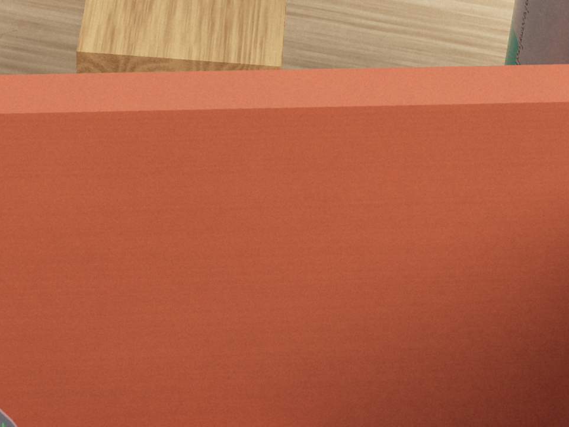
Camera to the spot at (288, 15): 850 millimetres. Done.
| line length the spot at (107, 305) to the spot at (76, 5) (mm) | 248 |
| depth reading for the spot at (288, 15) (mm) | 850 |
